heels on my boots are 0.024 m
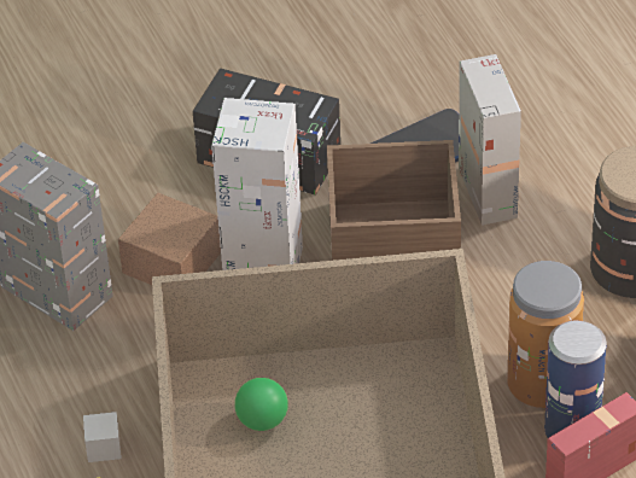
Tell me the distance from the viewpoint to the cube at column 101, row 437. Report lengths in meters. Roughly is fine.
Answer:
2.4 m
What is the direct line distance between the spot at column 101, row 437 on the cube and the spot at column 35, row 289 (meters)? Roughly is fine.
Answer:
0.2 m
